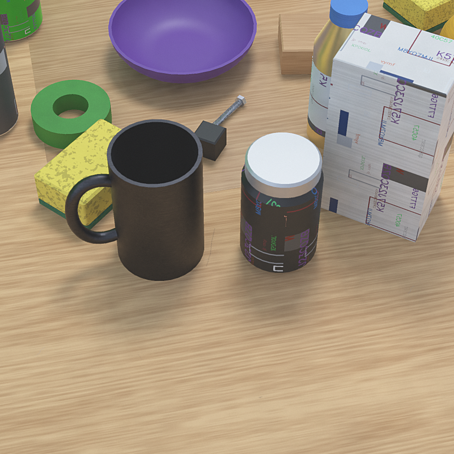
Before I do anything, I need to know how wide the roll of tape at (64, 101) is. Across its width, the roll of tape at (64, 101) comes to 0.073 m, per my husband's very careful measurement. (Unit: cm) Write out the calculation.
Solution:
Real size = 7.3 cm (from the question)
Answer: 7.3 cm
